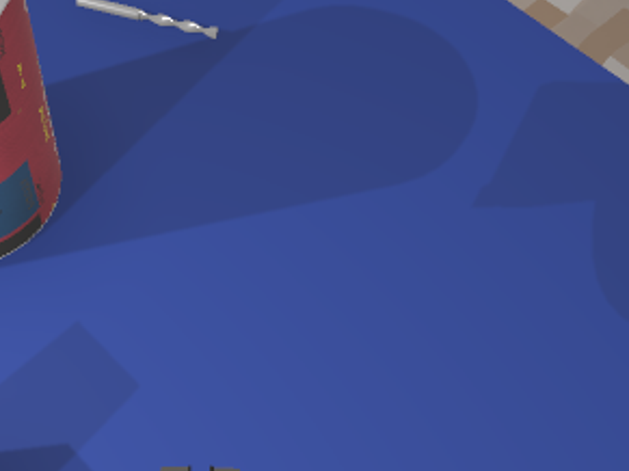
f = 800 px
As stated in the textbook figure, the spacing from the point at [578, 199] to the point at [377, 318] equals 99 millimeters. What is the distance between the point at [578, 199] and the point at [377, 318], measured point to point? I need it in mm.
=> 99 millimeters
